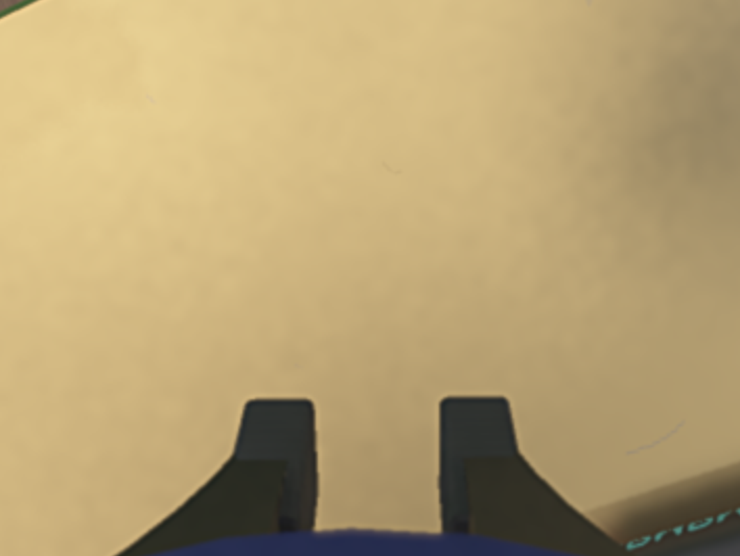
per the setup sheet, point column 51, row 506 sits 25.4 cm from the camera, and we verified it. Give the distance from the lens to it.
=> 25.4 cm
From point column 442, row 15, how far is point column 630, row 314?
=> approx. 6.3 cm
